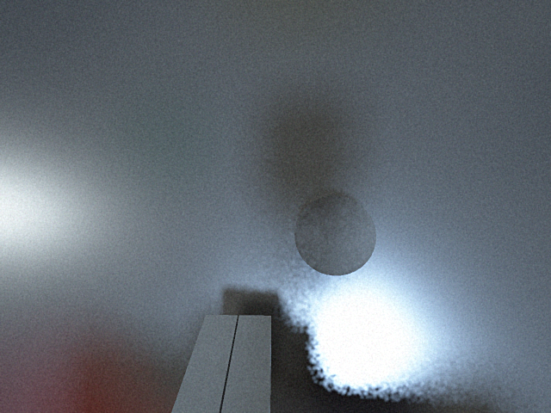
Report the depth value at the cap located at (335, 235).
8.2 centimeters
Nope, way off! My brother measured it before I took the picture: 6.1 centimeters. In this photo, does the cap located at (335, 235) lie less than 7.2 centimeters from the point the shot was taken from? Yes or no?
Yes
